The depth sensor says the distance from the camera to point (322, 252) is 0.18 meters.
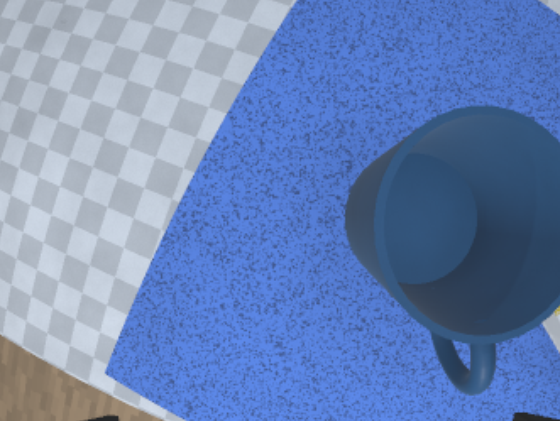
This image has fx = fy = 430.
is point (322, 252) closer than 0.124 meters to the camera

No.

